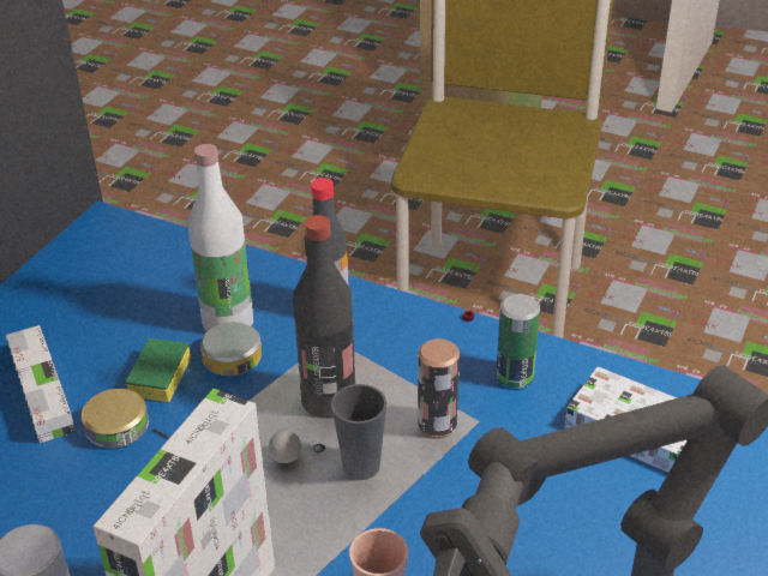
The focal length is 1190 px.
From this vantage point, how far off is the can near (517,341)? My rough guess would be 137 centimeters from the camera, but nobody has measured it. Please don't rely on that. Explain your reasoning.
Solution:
Real size: about 5.3 cm
Endpoints: (498, 340), (537, 342)
Apparent size = sqrt((537 - 498)^2 + (342 - 340)^2) = 39 px
Distance from the camera = focal length * real size / apparent size = 1190 * 5.3 / 39 = 161.7 cm
